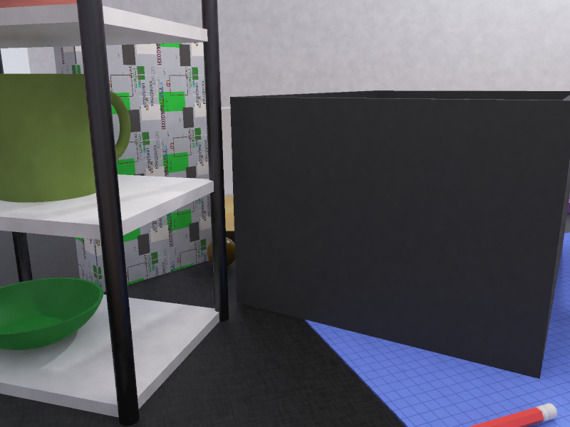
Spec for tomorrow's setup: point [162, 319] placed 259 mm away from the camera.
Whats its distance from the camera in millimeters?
499 millimeters
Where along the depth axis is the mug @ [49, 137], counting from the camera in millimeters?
389 millimeters
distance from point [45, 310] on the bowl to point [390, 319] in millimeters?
337 millimeters
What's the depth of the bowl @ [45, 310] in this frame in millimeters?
504 millimeters
